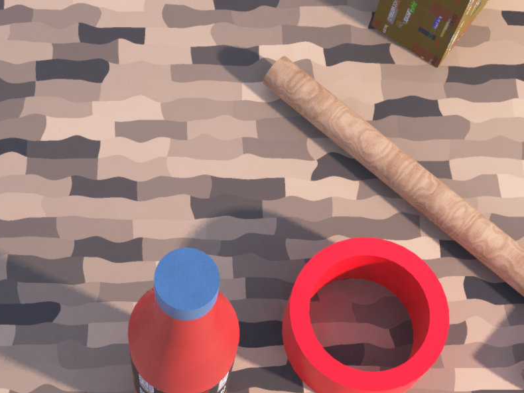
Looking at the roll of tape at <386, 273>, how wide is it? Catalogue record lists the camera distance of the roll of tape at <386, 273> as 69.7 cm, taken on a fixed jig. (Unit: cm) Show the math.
Distance from the camera ≈ 69.7 cm (your figure)
Edges: (302, 380), (423, 260)
Size in pixels = √((423 - 302)² + (380 - 260)²) = 170 px
Focal length ≈ 1090 px
Physical size = distance from the camera · size in pixels / focal length = 69.7 · 170 / 1090 = 10.9 cm
